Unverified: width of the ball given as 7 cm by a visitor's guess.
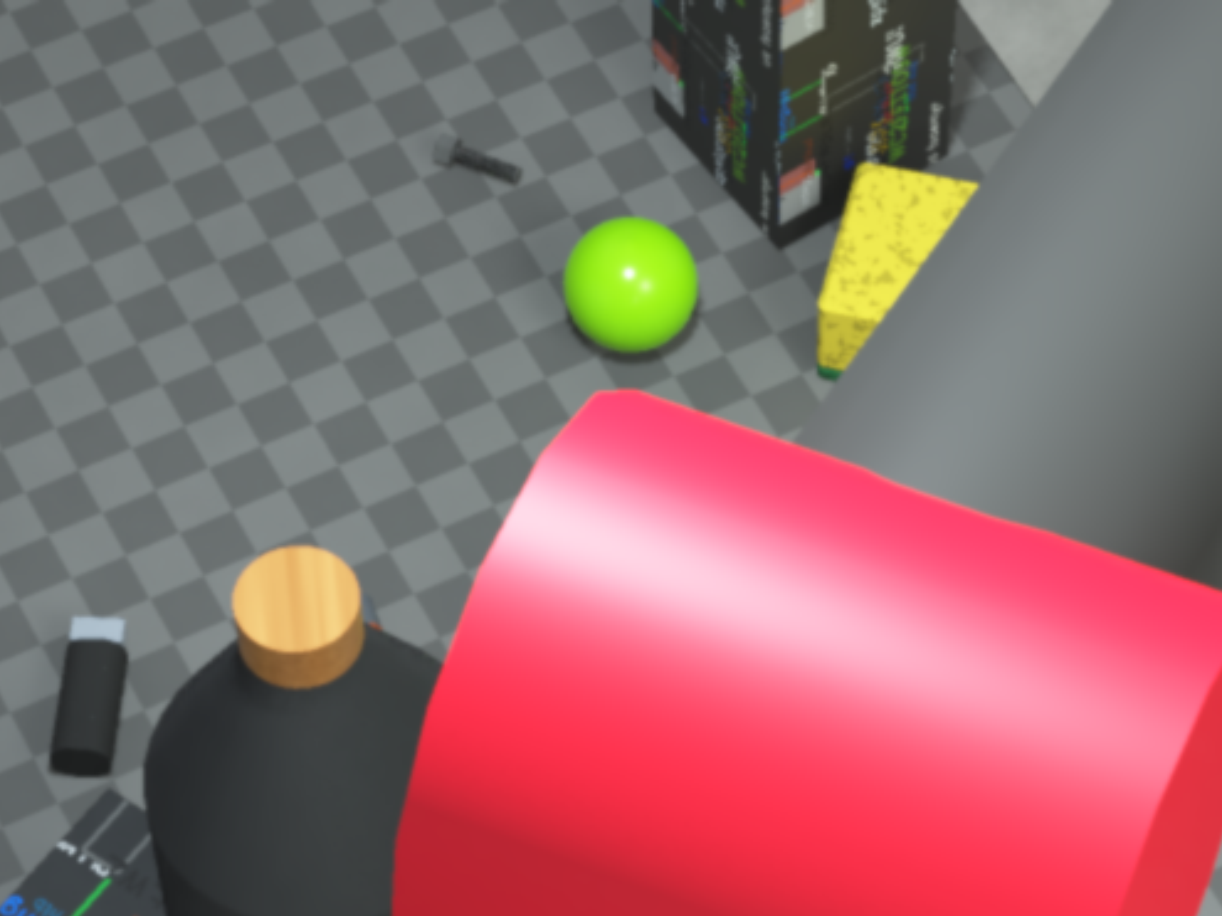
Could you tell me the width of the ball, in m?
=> Around 0.04 meters
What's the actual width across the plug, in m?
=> Around 0.02 meters
